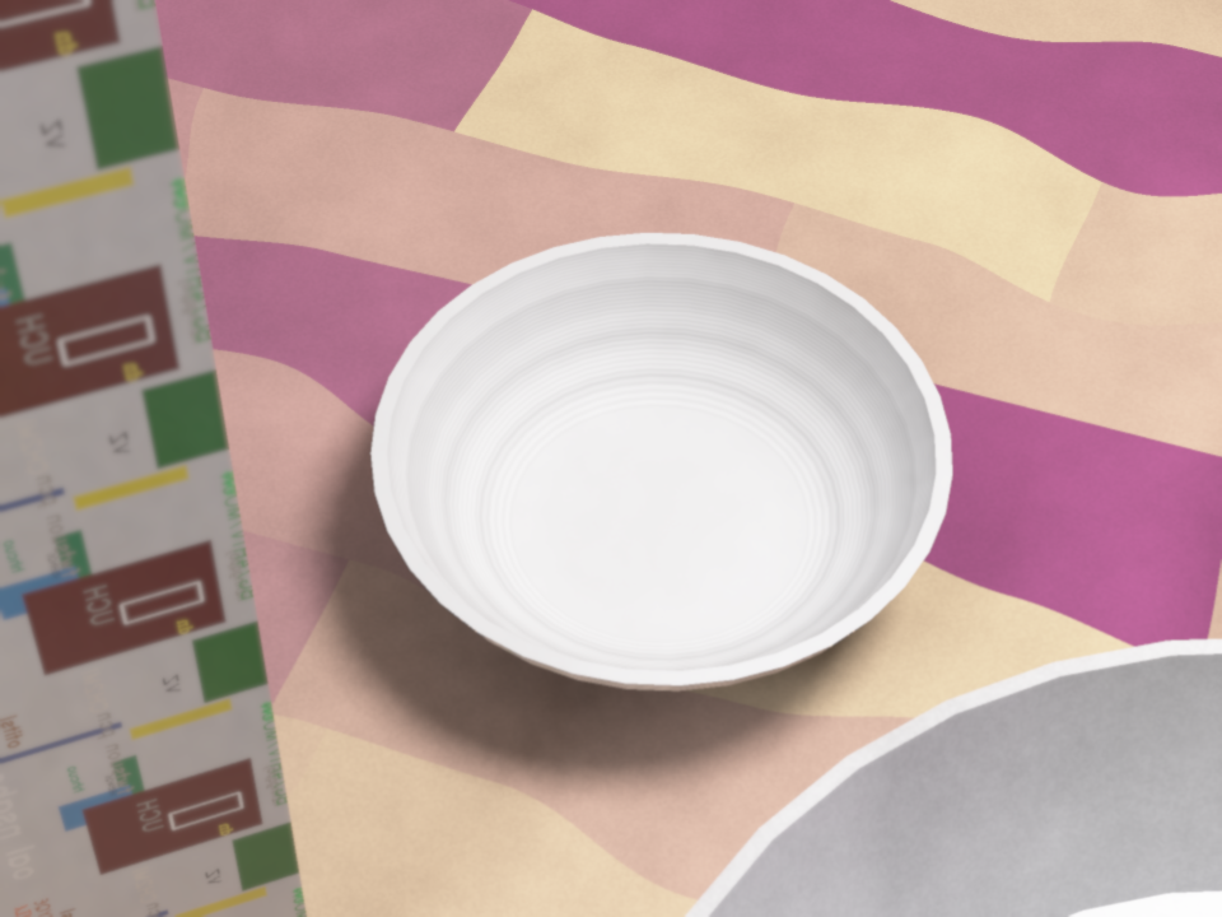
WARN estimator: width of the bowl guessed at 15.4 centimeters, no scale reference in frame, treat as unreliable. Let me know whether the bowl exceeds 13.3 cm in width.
No
